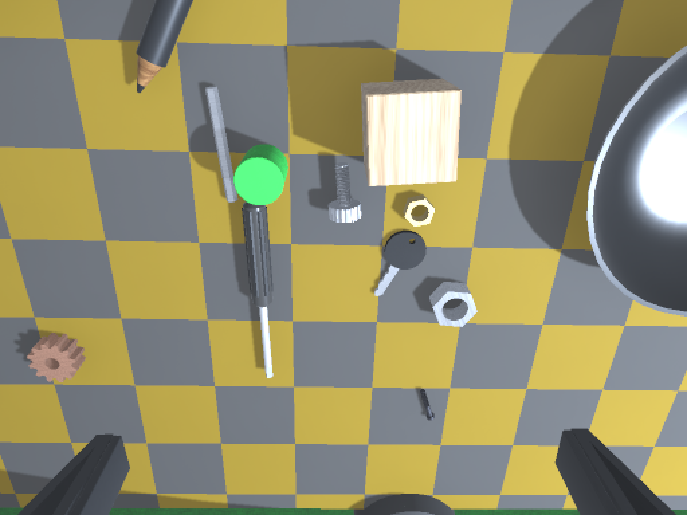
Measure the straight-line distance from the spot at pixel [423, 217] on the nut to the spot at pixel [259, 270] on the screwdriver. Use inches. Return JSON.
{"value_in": 4.1}
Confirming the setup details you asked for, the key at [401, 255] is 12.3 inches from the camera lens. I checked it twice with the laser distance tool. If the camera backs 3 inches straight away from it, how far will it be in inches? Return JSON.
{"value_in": 15.3}
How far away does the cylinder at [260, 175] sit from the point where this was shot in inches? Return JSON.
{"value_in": 10.2}
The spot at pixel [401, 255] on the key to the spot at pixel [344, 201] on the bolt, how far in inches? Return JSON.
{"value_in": 2.1}
